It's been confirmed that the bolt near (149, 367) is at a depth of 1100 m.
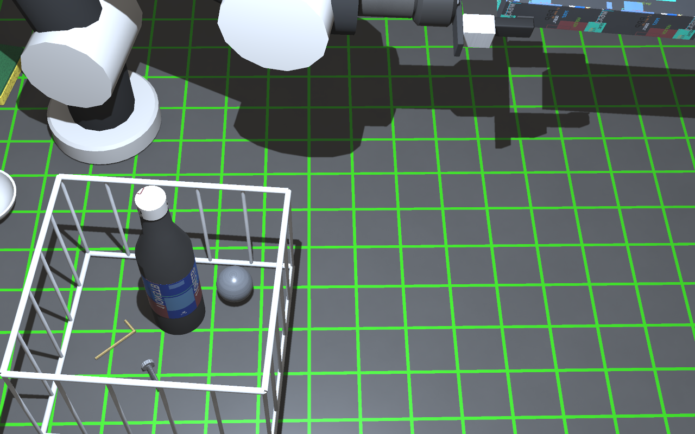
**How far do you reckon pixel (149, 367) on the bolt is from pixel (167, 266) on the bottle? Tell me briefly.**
It's about 149 mm.

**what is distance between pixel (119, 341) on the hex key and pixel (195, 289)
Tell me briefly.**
They're about 120 mm apart.

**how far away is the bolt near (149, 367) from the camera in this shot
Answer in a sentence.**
I think there's been a mix-up: it looks like 1082 mm, not 1100 m.

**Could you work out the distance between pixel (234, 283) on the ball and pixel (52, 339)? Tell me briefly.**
208 mm or so.

